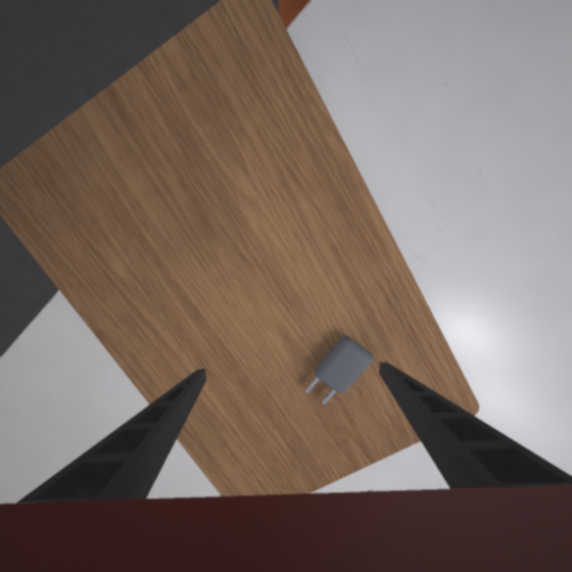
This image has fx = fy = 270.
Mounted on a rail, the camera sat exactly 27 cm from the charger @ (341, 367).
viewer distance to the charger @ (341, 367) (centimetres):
27
